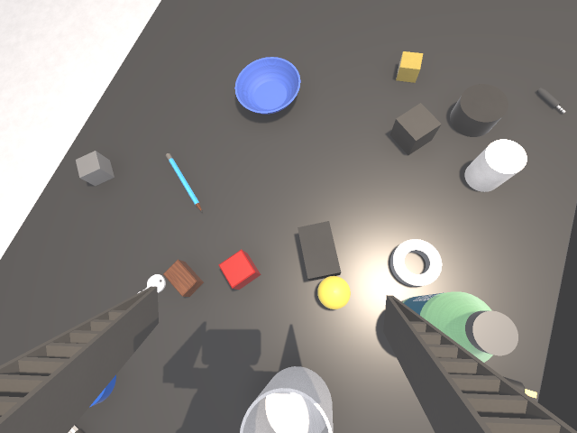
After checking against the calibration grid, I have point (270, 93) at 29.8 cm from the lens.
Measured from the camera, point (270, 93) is 29.8 cm away.
